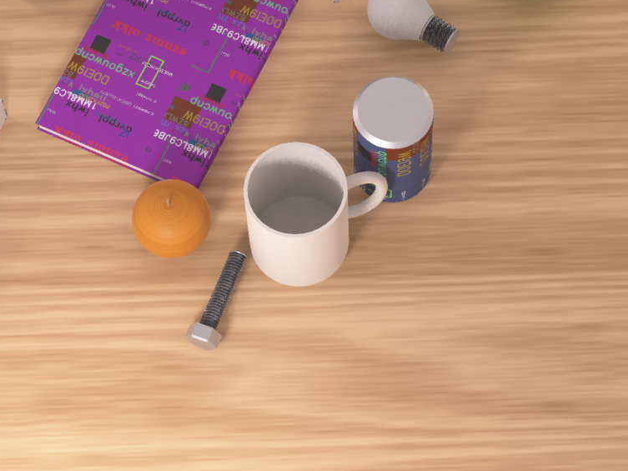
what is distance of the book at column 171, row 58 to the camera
approx. 7 feet
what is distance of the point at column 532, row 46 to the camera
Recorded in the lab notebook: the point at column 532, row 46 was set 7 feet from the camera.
7 feet
